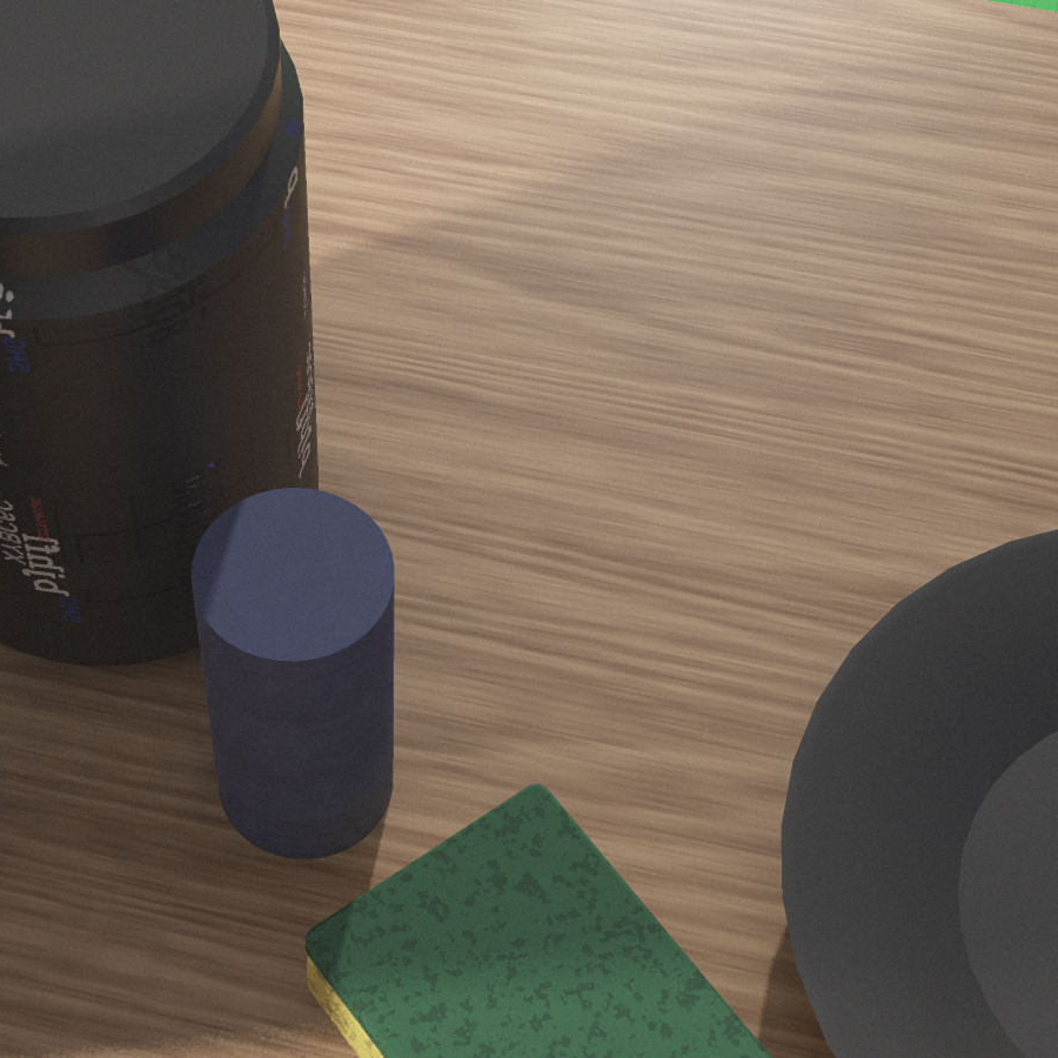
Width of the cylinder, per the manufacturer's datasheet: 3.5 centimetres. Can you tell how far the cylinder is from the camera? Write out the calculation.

Physical size = 3.5 cm (given)
Endpoints: (203, 673), (393, 673)
Apparent size = 393 − 203 = 190 px
Focal length ≈ 2450 px
Distance from the camera = focal length × physical size ÷ apparent size = 2450 × 3.5 ÷ 190 = 45.1 cm
